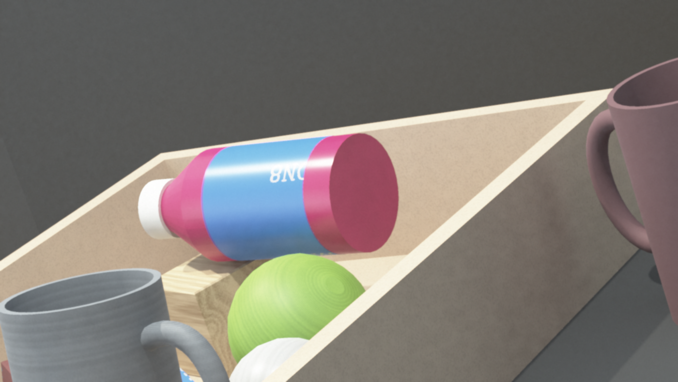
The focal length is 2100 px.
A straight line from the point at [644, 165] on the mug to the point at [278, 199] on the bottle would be 7.2 inches long.
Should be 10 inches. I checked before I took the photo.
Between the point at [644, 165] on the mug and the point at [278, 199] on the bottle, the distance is 10 inches.
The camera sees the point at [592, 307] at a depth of 53 inches.
